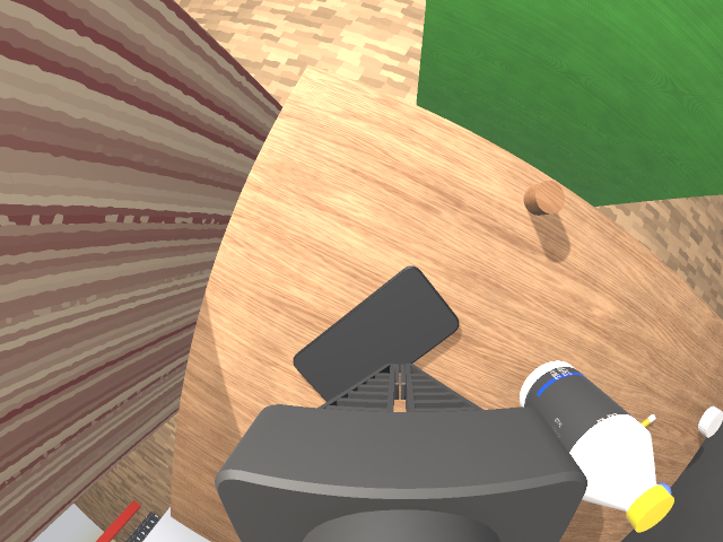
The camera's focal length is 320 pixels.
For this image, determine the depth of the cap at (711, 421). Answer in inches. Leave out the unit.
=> 8.3
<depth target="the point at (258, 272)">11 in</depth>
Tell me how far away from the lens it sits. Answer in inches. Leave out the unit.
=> 11
